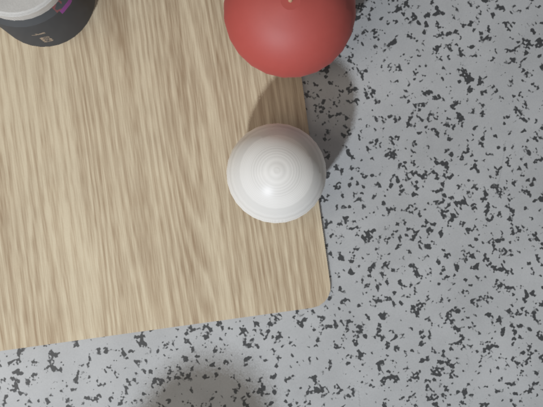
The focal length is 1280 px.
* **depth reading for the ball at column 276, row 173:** 70 cm
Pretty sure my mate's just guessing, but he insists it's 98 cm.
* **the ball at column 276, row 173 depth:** 70 cm
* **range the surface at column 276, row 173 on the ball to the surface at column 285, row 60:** 6 cm
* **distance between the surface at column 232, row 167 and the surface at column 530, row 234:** 18 cm
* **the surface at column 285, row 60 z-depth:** 70 cm
